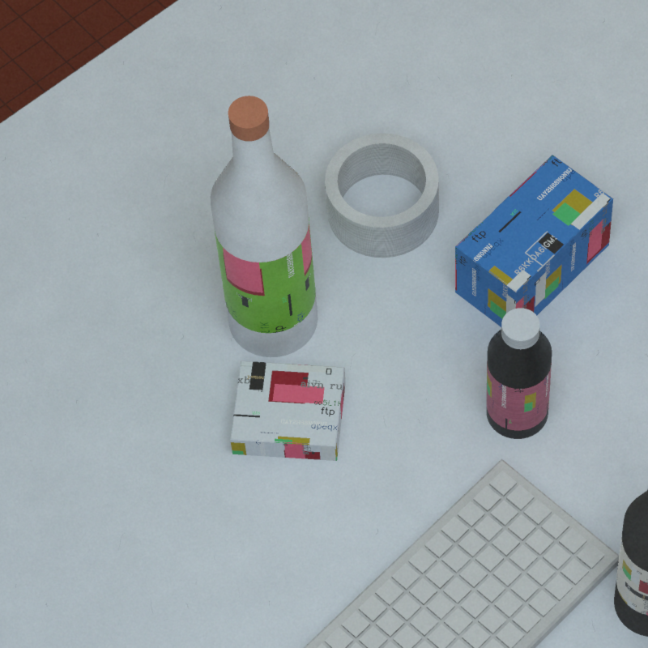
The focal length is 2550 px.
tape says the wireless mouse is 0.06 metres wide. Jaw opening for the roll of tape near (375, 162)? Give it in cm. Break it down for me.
Depth ≈ 217.6 cm
Edges: (326, 195), (438, 195)
Size in the image = 438 - 326 = 112 px
Real size = depth × size in the image / focal length = 217.6 × 112 / 2550 = 9.6 cm
